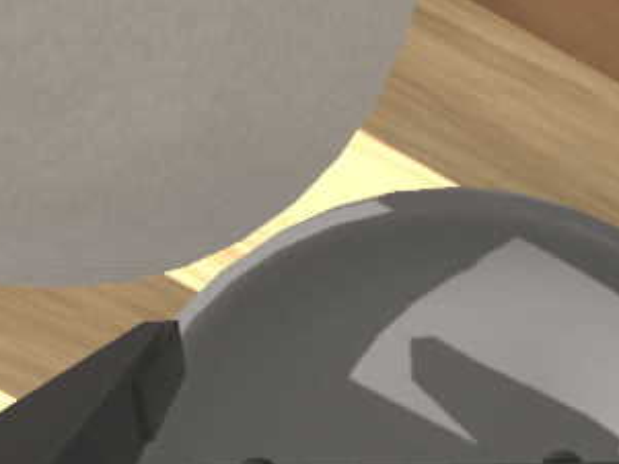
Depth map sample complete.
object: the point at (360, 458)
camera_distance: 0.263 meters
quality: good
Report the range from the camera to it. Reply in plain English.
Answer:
In camera coordinates, the point at (360, 458) has a depth of 0.263 meters.
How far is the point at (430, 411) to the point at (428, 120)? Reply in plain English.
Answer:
Taking depth into account, the point at (430, 411) and the point at (428, 120) are 0.102 meters apart.
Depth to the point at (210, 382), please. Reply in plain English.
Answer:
The point at (210, 382) has a depth from the camera of 0.233 meters.
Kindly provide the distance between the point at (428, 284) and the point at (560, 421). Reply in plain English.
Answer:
The segment joining the point at (428, 284) and the point at (560, 421) has a length of 0.07 meters.
